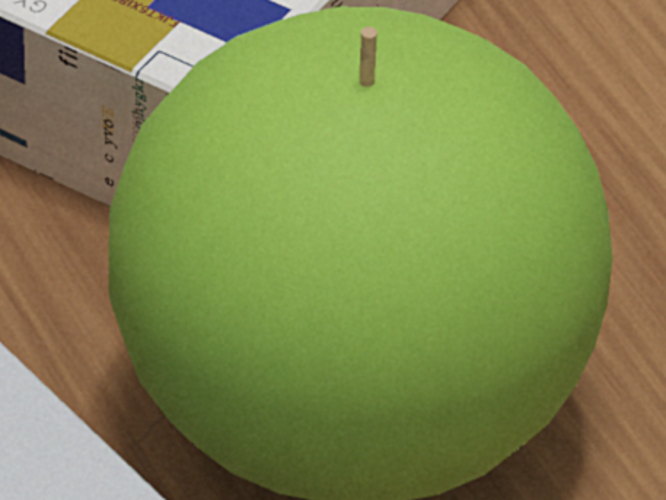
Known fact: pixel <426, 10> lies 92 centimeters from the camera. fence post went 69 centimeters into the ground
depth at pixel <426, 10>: 92 centimeters
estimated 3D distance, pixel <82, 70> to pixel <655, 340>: 12.5 centimeters
